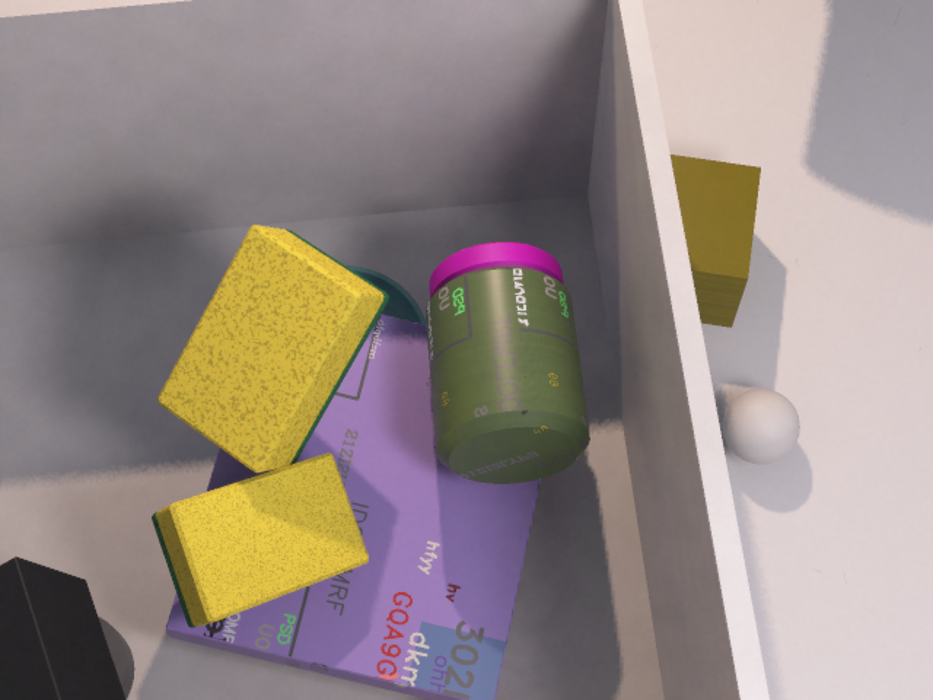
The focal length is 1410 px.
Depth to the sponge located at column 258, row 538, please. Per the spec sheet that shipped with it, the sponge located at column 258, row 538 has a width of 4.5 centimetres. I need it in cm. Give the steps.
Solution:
Real size ≈ 4.5 cm (as stated)
Opposite edges: (239, 481), (279, 595)
Apparent size = √((279 − 239)² + (595 − 481)²) = 121 px
Depth = focal length × real size / apparent size = 1410 × 4.5 / 121 = 52.4 cm
